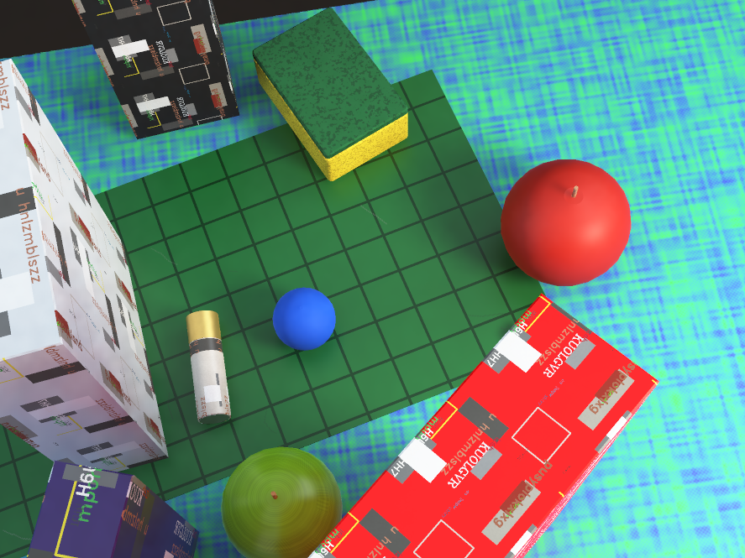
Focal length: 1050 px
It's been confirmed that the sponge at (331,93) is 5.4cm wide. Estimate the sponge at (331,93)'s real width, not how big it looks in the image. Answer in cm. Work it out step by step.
Real size ~ 5.4 cm (given)
So the width is 5.4 cm.
